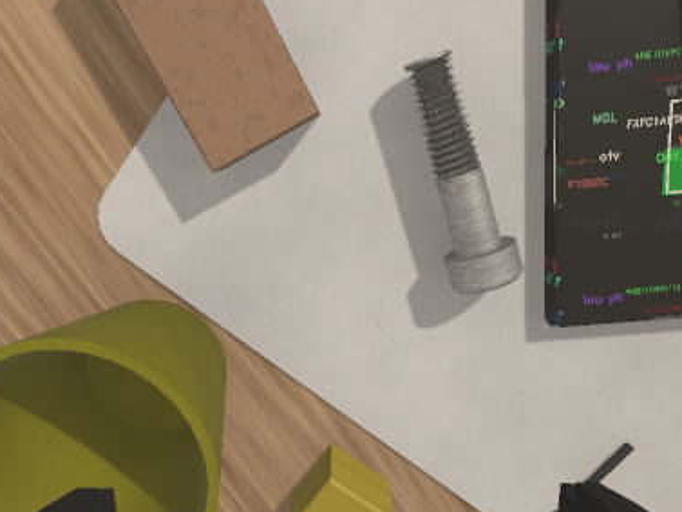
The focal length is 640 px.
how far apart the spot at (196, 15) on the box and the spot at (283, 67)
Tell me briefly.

The distance is about 29 mm.

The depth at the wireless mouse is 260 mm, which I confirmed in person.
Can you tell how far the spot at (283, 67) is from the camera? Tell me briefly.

About 198 mm.

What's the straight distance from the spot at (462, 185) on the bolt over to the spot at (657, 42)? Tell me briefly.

It comes to 74 mm.

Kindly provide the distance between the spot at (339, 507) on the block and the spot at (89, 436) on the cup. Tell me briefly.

Around 94 mm.

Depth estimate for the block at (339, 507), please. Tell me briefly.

225 mm or so.

